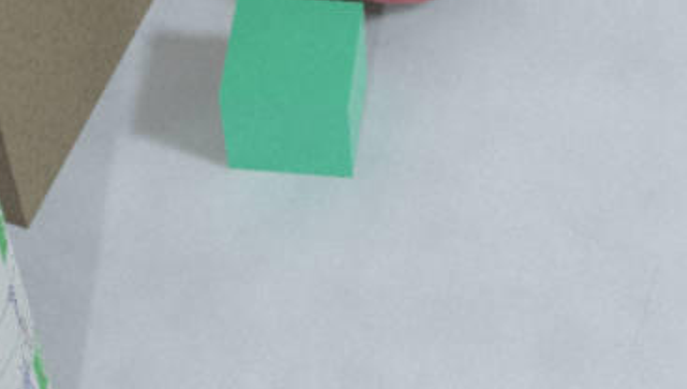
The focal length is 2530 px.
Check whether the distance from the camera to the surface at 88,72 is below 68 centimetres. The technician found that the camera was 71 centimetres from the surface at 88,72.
No
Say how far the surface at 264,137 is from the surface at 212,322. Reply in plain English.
A straight line from the surface at 264,137 to the surface at 212,322 would be 5.3 centimetres long.
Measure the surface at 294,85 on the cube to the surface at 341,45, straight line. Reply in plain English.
As the crow flies, the surface at 294,85 on the cube to the surface at 341,45 is 1.8 centimetres.
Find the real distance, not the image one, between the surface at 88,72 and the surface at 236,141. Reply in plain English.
The vector from the surface at 88,72 to the surface at 236,141 has a length of 4.8 centimetres.
